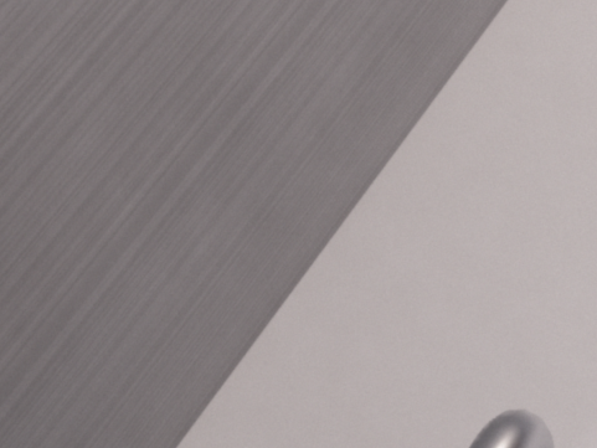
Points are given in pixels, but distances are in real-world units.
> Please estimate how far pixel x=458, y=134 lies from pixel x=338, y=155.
4.5 cm
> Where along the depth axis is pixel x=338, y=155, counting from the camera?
58.6 cm
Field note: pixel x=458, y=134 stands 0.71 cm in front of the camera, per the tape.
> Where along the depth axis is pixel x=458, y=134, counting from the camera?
0.71 cm can't be right. It looks like about 62.2 cm.
